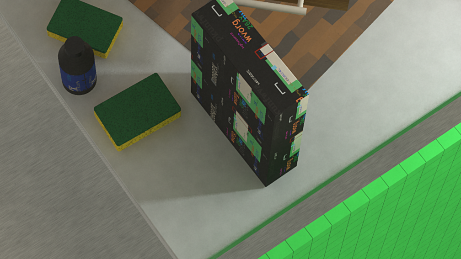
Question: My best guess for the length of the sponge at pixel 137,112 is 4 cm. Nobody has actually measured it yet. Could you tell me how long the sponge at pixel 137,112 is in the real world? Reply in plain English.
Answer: Estimated 12 cm.

